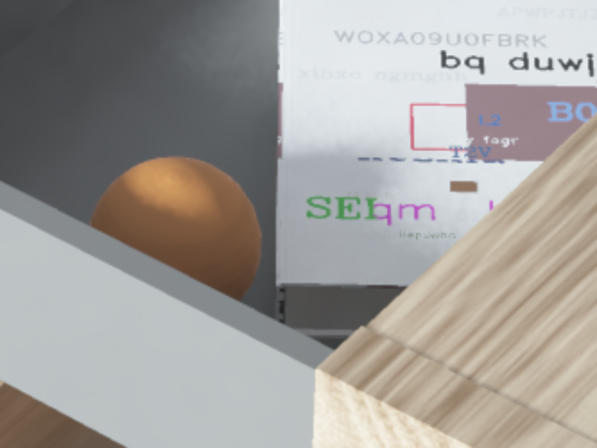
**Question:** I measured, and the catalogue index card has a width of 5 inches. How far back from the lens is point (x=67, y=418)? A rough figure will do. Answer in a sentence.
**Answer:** The z-distance from the camera to point (x=67, y=418) is 53 inches.

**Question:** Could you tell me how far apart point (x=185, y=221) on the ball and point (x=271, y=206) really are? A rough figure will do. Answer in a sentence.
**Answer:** Point (x=185, y=221) on the ball and point (x=271, y=206) are 3 inches apart.

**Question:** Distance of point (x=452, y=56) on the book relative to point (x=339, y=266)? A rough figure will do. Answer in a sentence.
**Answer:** Going straight from point (x=452, y=56) on the book to point (x=339, y=266) covers 3 inches.

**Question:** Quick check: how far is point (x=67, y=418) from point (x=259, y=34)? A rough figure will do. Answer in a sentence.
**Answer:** The vector from point (x=67, y=418) to point (x=259, y=34) has a length of 11 inches.

